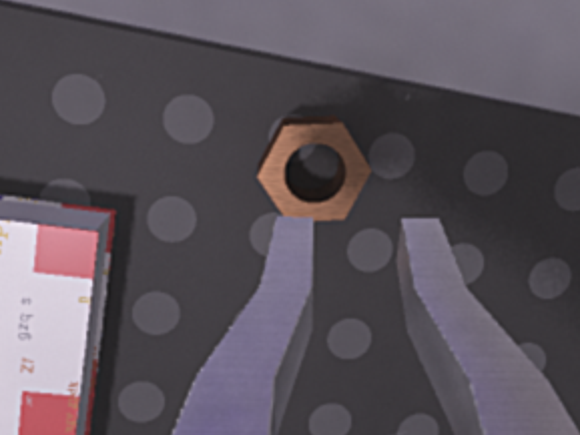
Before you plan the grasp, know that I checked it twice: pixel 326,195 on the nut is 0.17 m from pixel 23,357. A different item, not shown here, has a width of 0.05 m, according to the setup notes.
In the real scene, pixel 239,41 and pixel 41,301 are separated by 0.91 m, point to point.
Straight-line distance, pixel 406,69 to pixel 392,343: 0.91 m.
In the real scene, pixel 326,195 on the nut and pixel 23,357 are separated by 0.17 m, point to point.
